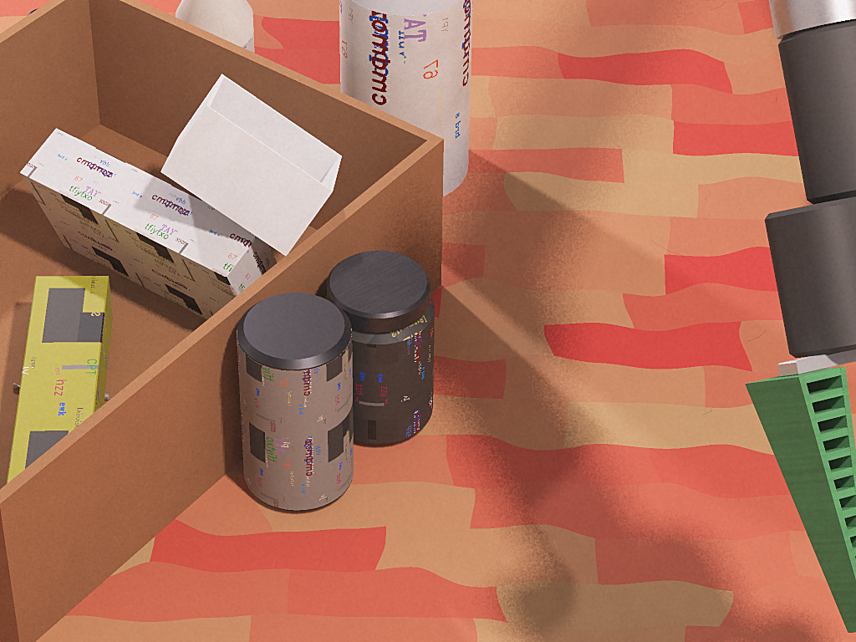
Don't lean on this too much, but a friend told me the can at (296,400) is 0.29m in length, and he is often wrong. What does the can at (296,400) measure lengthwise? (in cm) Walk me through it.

Distance from the camera ≈ 148.2 cm
Opposite edges: (293, 292), (298, 510)
Size in pixels = √((298 − 293)² + (510 − 292)²) = 218 px
Focal length ≈ 2530 px
Physical size = distance from the camera × size in pixels ÷ focal length = 148.2 × 218 ÷ 2530 = 12.8 cm
